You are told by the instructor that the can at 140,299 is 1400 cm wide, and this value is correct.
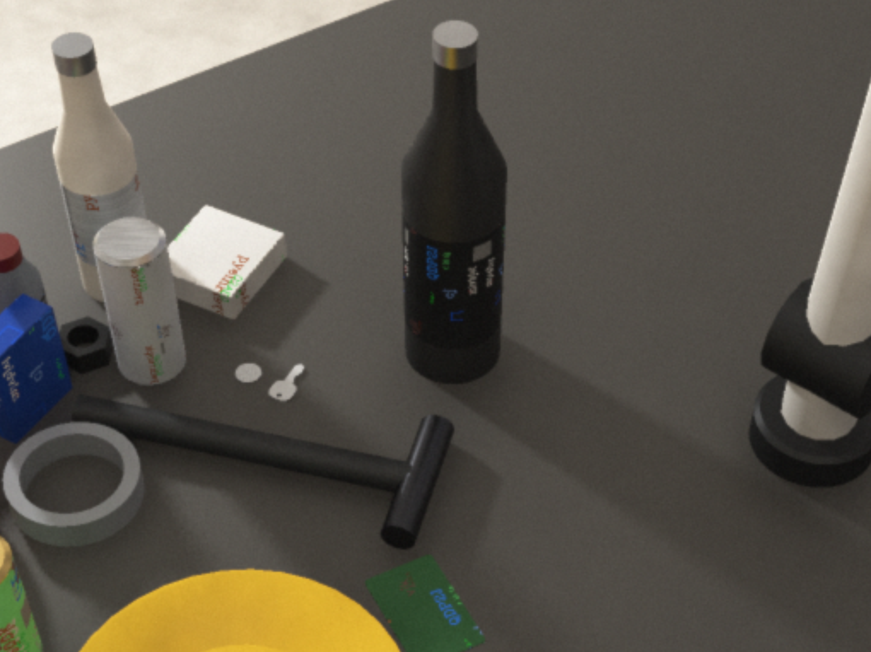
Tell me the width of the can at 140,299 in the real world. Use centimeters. It looks closer to 5 cm, so I'd double-check that 1400 cm.
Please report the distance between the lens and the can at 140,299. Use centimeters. 126 cm
